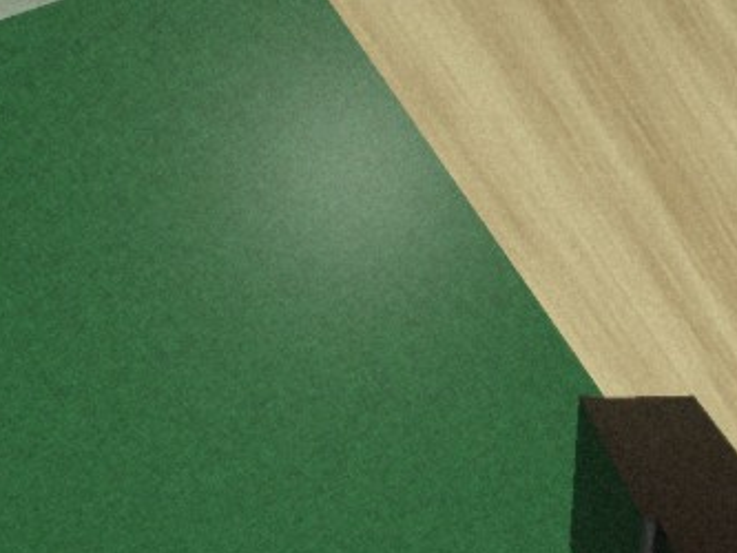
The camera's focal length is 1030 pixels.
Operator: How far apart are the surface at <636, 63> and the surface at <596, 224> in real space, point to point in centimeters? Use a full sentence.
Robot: A string stretched from the surface at <636, 63> to the surface at <596, 224> would measure 3.3 centimetres.
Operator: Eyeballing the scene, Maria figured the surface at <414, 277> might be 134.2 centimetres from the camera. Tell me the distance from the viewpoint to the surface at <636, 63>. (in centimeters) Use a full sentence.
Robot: The surface at <636, 63> is at a depth of 20.2 centimetres.
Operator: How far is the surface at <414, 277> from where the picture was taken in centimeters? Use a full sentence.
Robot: The distance between the lens and the surface at <414, 277> is 122.1 centimetres.
